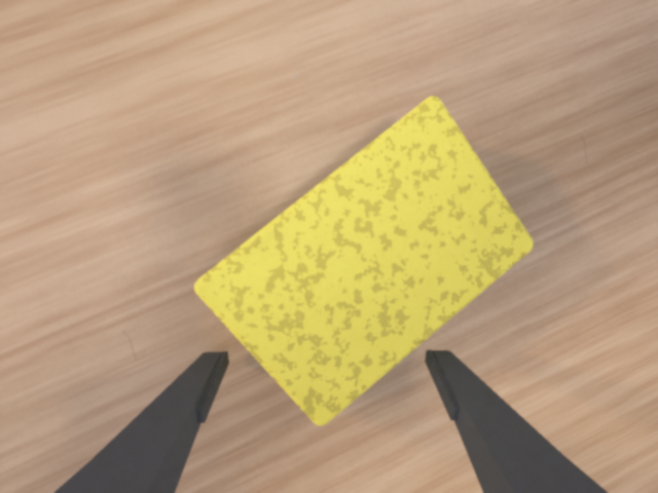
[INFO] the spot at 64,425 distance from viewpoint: 4.8 in
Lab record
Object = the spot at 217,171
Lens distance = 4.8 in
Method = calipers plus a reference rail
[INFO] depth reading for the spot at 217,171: 4.8 in
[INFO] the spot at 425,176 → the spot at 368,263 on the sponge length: 1.3 in
